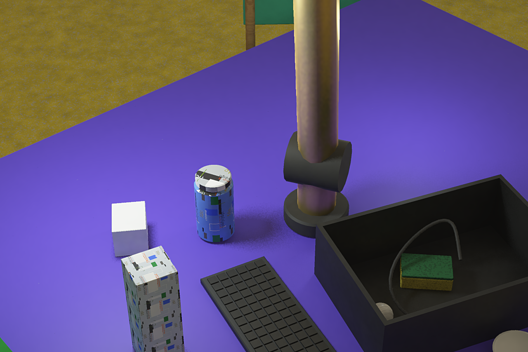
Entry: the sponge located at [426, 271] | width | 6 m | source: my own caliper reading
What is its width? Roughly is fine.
It looks closer to 6 cm, so I'd double-check that 6 m.
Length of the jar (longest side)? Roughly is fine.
approx. 15 cm
